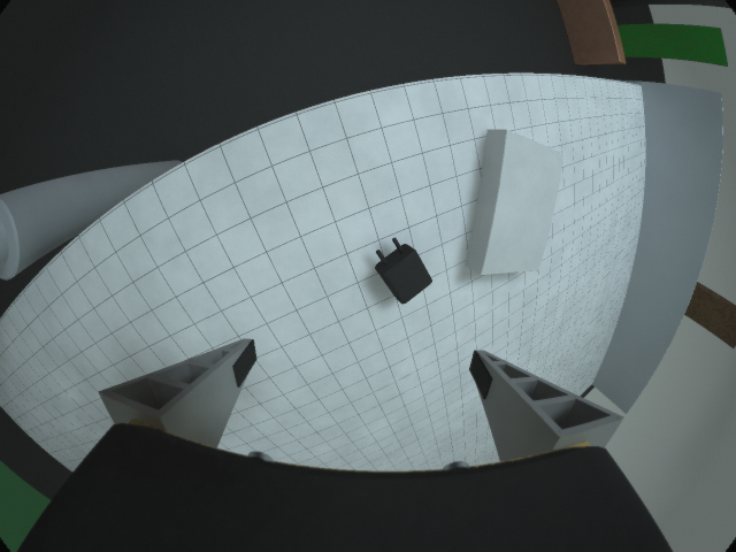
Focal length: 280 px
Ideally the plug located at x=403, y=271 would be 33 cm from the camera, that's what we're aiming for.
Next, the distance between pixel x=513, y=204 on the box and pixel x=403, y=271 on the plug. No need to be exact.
~14 cm
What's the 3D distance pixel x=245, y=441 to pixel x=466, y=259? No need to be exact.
~38 cm
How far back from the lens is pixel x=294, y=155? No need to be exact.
~21 cm
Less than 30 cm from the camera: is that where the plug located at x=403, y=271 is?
yes
